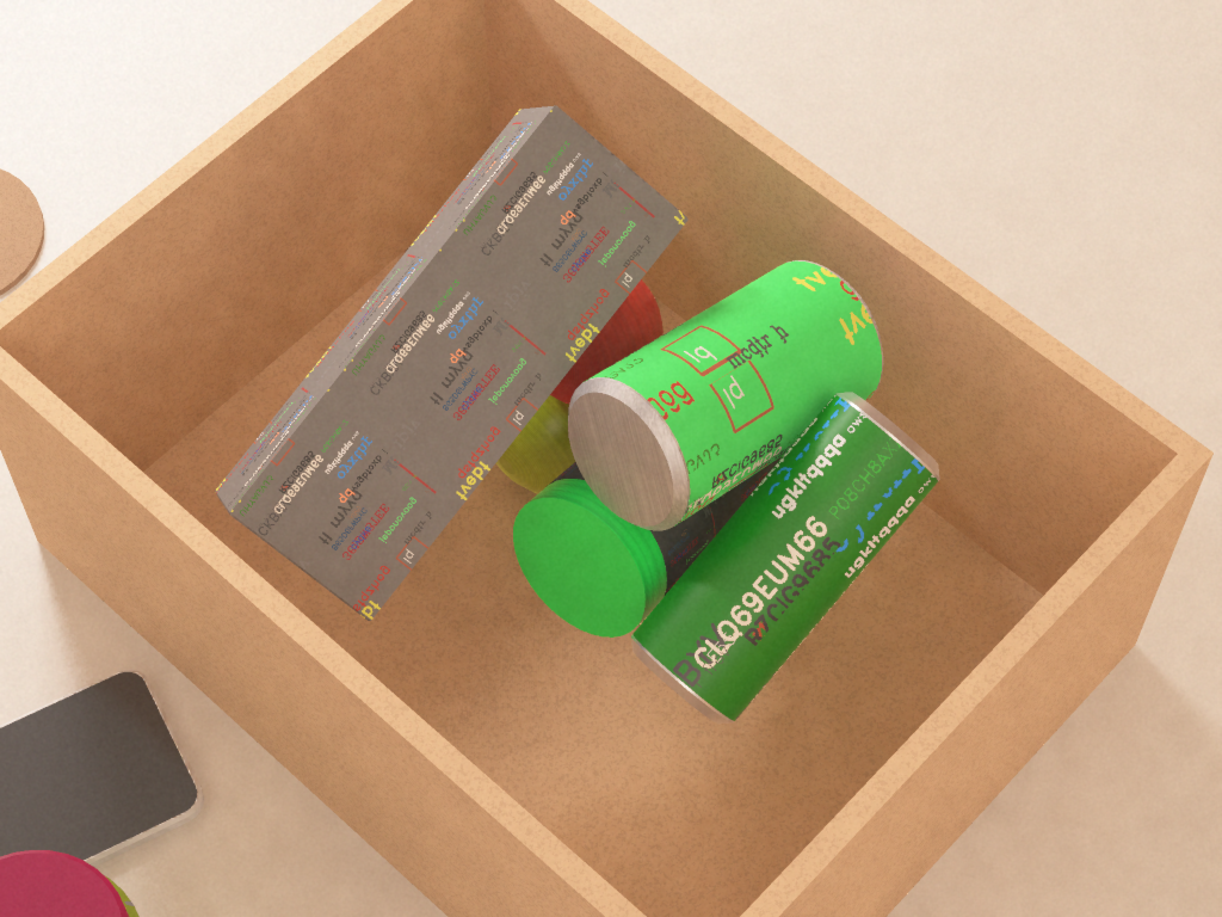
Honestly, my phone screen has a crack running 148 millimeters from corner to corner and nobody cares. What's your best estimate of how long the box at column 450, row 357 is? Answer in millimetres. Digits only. 203
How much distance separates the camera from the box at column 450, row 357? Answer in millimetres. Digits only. 992
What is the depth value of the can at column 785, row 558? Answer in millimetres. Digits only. 978
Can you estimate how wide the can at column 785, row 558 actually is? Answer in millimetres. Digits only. 52
